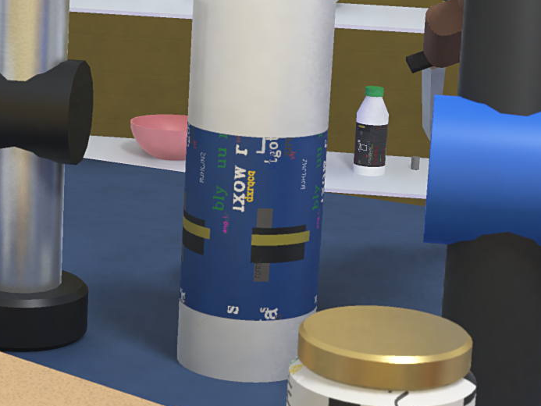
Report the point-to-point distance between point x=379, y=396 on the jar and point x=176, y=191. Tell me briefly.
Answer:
Straight-line distance, point x=379, y=396 on the jar to point x=176, y=191: 85.6 cm.
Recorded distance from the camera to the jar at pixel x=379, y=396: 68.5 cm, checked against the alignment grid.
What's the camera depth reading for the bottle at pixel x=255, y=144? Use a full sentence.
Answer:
The distance from the camera to the bottle at pixel x=255, y=144 is 99.8 cm.
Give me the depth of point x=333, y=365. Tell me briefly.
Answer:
The depth of point x=333, y=365 is 69 cm.
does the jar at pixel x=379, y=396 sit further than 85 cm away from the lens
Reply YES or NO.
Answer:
NO
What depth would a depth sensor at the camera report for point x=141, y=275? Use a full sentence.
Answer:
Relative to the camera, point x=141, y=275 sits at a depth of 125.1 cm.
